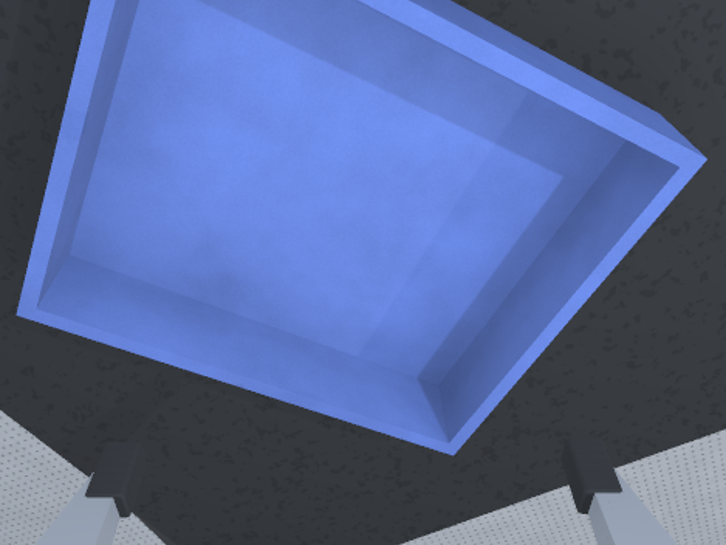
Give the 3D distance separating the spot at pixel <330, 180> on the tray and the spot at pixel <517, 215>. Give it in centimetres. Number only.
8
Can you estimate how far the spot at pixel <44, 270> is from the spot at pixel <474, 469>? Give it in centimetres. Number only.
25.2
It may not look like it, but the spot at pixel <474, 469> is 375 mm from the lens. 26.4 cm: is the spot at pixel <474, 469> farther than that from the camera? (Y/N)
Y
